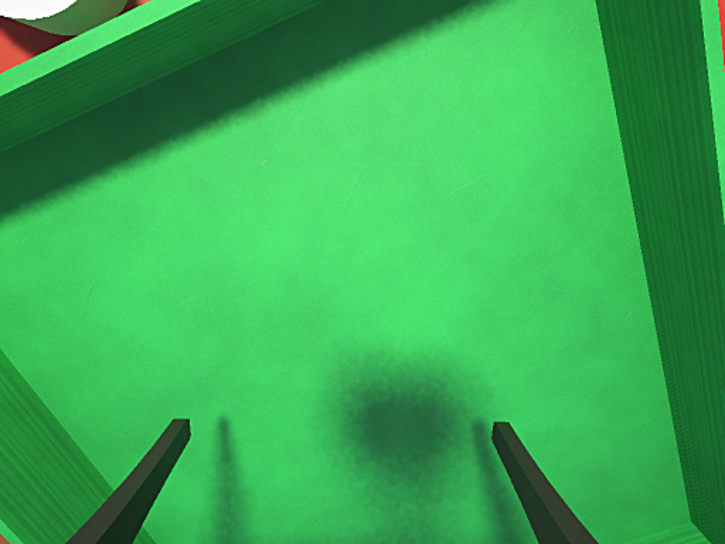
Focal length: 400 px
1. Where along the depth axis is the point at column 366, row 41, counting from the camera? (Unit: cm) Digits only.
13.2
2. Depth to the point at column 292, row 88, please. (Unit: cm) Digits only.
13.6
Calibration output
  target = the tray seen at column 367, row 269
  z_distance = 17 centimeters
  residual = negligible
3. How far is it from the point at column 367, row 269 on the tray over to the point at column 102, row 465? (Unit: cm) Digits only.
16.5
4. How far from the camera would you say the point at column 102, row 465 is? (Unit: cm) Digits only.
19.7
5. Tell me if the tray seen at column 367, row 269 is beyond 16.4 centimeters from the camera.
yes
